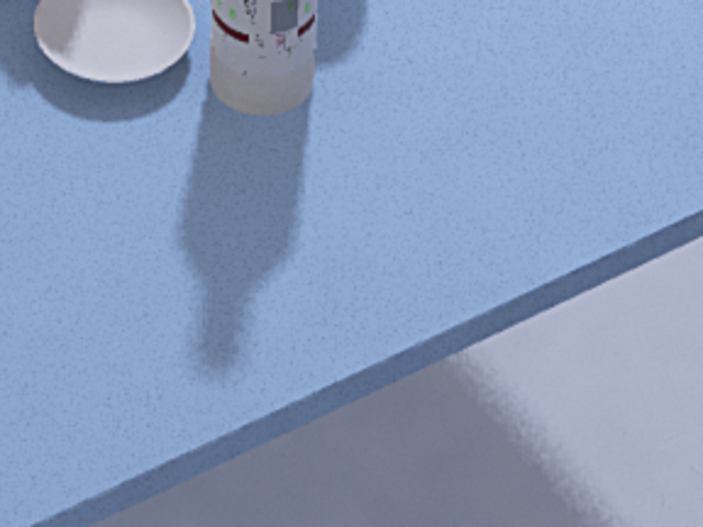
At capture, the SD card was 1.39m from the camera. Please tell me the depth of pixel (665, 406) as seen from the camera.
Around 4.94m.
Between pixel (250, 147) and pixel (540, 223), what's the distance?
Around 0.22m.
